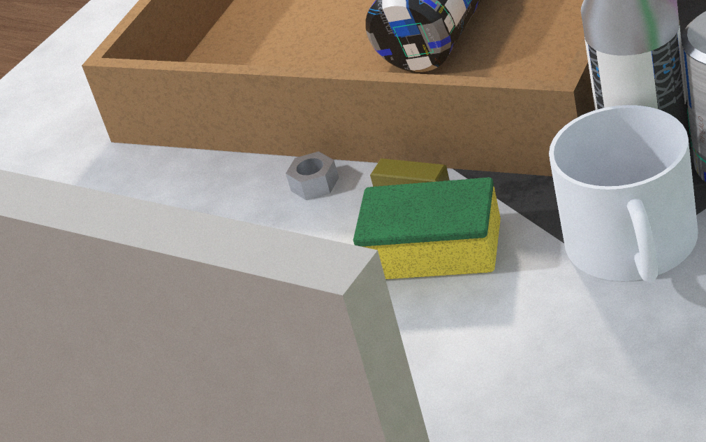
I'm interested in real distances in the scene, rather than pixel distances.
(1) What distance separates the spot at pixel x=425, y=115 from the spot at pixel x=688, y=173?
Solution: roughly 212 mm
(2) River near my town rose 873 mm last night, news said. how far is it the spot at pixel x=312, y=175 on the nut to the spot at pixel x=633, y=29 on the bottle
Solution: About 272 mm apart.
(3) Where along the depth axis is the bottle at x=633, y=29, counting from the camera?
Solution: It's about 979 mm away.
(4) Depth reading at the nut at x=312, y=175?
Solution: About 1131 mm from the camera.
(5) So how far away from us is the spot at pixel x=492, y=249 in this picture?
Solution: The camera is 1028 mm from the spot at pixel x=492, y=249.
